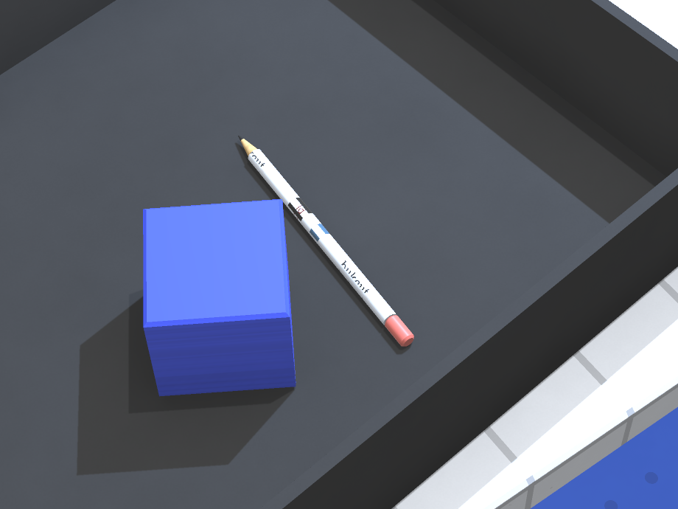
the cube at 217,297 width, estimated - 5.7 cm
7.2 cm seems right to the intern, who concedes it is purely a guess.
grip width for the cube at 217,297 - 5.7 cm
